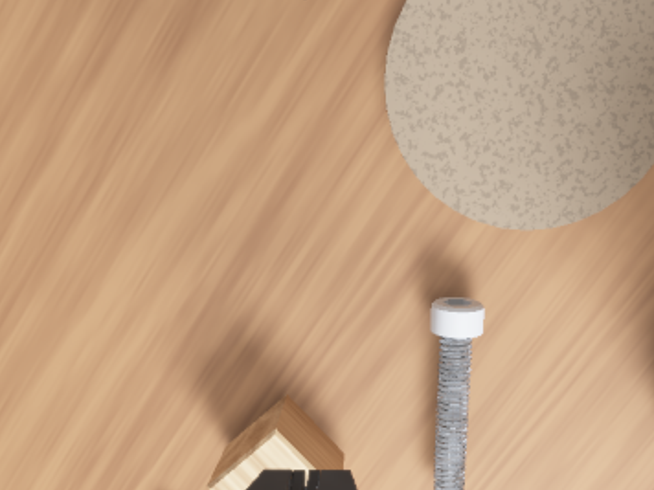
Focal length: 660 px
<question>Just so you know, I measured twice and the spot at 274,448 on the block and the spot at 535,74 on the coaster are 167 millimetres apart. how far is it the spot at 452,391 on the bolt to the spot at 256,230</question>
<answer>Approximately 100 millimetres.</answer>
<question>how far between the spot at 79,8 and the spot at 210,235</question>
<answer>Approximately 95 millimetres.</answer>
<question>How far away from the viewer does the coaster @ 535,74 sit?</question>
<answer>Approximately 242 millimetres.</answer>
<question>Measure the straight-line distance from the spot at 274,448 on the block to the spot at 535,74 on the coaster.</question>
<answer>167 millimetres.</answer>
